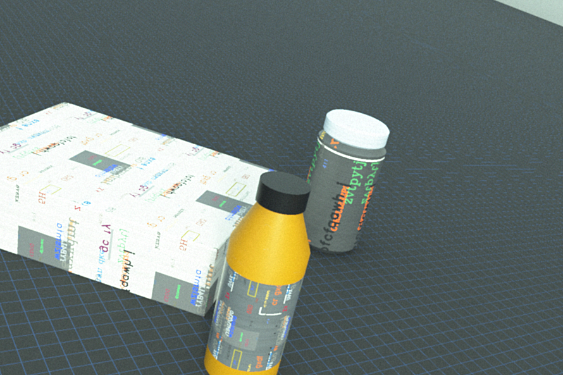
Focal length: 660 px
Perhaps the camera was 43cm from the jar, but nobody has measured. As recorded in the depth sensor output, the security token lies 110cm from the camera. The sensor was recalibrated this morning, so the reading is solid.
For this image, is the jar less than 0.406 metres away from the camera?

nope

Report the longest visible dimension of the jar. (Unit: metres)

0.128

